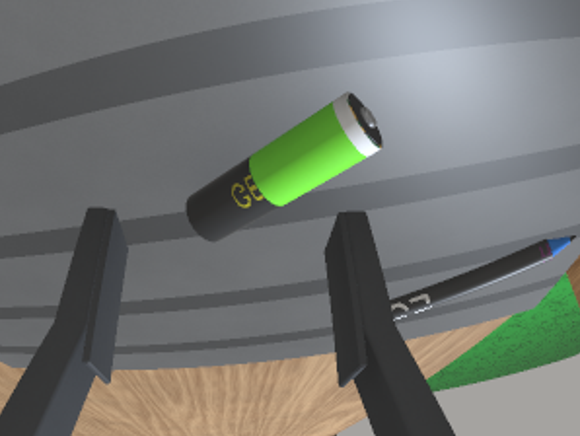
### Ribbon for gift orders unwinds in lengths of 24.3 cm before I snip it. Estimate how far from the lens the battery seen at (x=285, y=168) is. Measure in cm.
9.5 cm

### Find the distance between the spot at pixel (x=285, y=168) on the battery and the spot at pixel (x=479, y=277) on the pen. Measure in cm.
12.1 cm

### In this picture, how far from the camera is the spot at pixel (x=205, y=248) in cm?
14.2 cm

